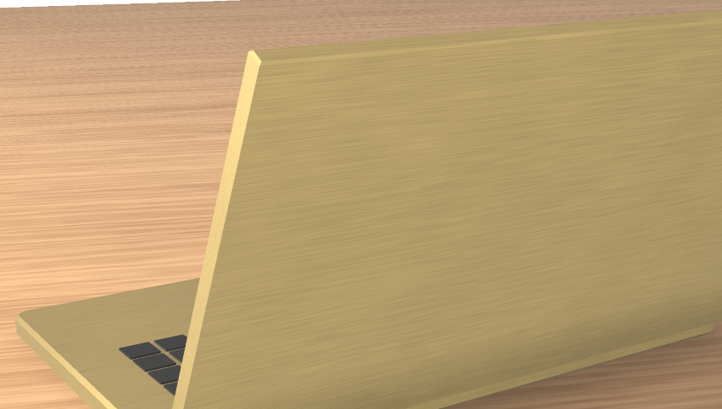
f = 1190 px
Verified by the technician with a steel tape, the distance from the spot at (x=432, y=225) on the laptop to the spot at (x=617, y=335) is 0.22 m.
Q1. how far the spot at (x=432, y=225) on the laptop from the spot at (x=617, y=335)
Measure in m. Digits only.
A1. 0.22

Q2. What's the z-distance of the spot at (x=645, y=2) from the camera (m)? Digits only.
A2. 3.315

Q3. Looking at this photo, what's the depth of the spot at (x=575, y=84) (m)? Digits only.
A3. 0.542

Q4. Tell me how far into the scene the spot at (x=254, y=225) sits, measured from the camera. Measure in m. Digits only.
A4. 0.497

